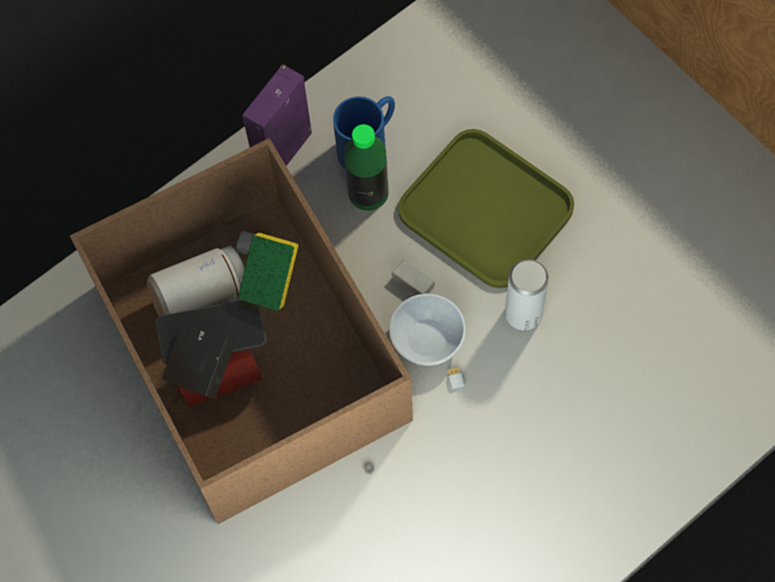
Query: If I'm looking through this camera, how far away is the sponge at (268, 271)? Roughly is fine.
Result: 7 feet or so.
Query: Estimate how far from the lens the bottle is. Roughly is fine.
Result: I'd estimate 7 feet.
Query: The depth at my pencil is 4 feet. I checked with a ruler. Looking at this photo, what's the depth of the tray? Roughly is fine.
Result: Roughly 7 feet from the viewpoint.
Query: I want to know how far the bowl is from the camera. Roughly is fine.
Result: Close to 7 feet.
